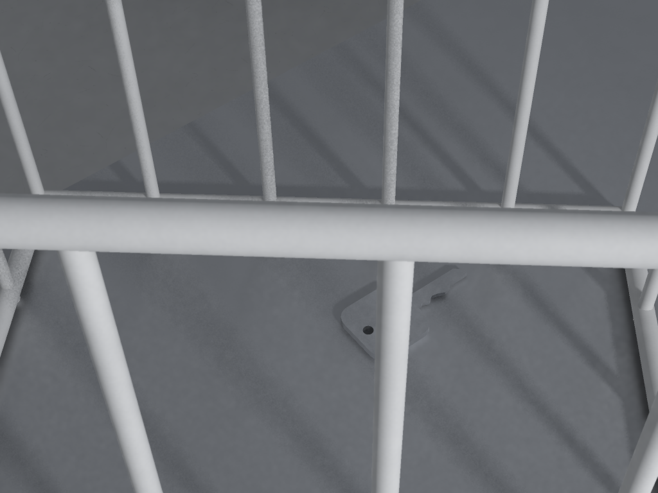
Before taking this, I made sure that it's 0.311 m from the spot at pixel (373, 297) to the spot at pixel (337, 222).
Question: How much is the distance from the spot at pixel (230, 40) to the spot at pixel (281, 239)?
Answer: Straight line: 2.087 m.

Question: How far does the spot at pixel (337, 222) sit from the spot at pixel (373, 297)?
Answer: I get 0.311 m.

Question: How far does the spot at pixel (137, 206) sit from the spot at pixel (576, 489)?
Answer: Straight line: 0.297 m.

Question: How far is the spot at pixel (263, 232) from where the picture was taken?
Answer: 0.18 m.

